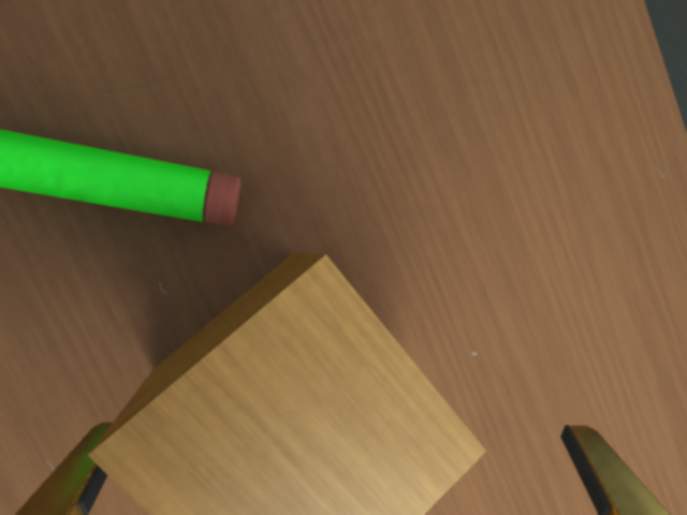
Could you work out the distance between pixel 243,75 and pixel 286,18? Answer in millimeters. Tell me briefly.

About 23 millimeters.

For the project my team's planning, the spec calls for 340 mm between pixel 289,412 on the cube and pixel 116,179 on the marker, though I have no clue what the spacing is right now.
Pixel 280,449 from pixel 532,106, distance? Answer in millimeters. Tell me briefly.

Around 144 millimeters, point to point.

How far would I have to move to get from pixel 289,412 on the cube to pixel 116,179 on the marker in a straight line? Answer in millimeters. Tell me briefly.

Estimated: 77 millimeters.

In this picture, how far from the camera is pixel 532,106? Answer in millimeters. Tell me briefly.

Roughly 158 millimeters.

